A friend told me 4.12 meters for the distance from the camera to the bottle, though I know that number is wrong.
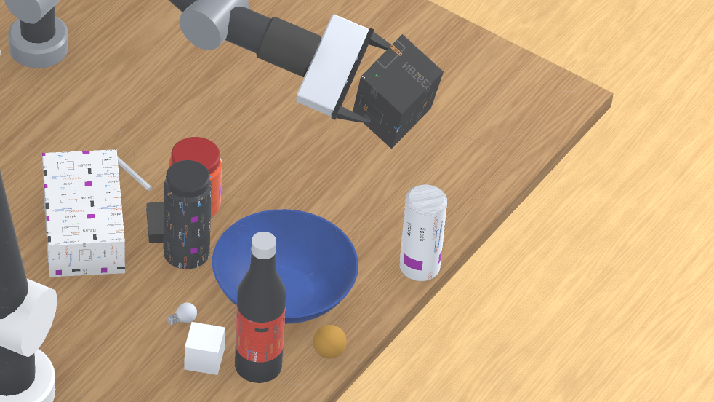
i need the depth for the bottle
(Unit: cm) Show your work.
Real span ≈ 5.8 cm
Edge pixels: (237, 306), (284, 308)
Span in pixels = √((284 - 237)² + (308 - 306)²) = 47 px
Focal length ≈ 2940 px
Distance from the camera = focal length · real span / span in pixels = 2940 · 5.8 / 47 = 362.8 cm
